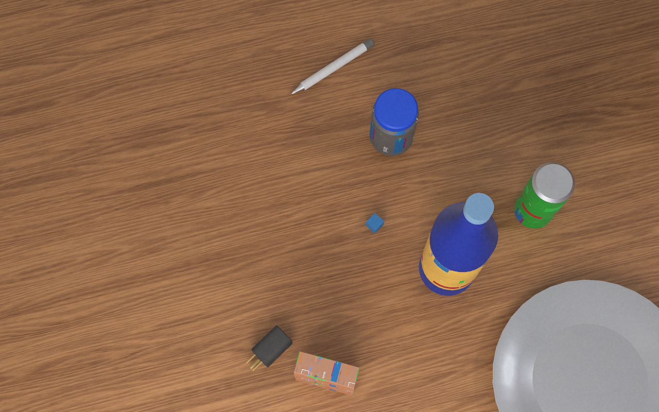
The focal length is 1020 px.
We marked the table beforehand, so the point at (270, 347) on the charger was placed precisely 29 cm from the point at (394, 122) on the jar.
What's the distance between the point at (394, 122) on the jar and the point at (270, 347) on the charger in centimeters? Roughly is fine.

29 cm.

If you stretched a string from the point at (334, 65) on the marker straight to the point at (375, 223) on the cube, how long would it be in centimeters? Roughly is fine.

21 cm.

